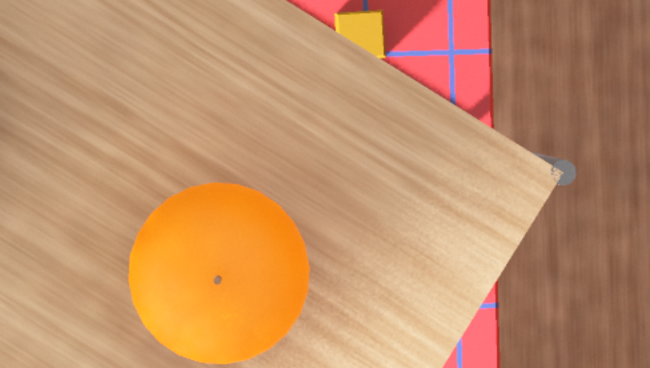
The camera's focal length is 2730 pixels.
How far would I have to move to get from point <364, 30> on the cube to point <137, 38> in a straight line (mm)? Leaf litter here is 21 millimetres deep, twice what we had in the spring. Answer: 586 millimetres.
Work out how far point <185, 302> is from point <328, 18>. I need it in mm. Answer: 672 millimetres.
